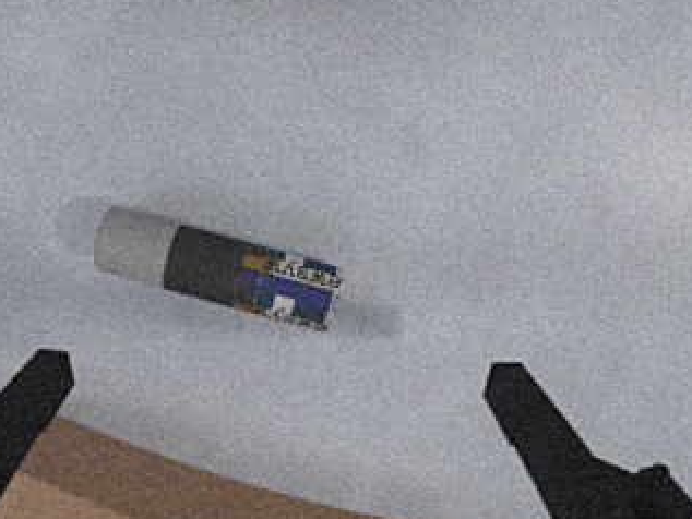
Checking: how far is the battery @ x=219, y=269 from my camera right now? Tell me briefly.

In camera coordinates, the battery @ x=219, y=269 has a depth of 11.8 centimetres.

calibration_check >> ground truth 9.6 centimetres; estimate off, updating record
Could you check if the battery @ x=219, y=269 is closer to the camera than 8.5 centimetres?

No

